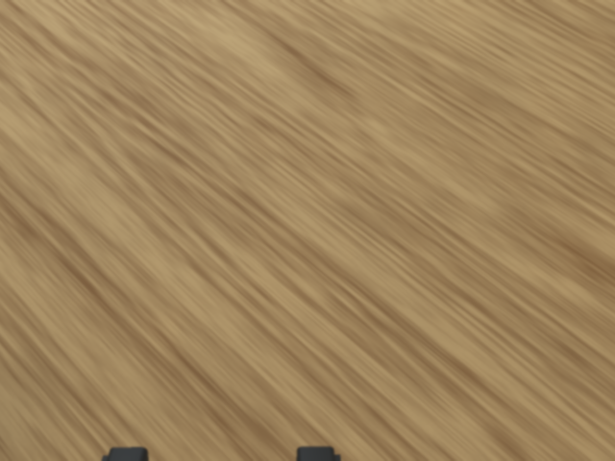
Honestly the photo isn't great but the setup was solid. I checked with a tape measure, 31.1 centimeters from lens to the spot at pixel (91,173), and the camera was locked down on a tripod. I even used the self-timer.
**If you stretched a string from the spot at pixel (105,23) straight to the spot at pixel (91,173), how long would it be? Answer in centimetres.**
11.8 centimeters

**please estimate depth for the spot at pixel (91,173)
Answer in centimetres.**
31.1 centimeters

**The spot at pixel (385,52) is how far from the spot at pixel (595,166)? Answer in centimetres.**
13.6 centimeters

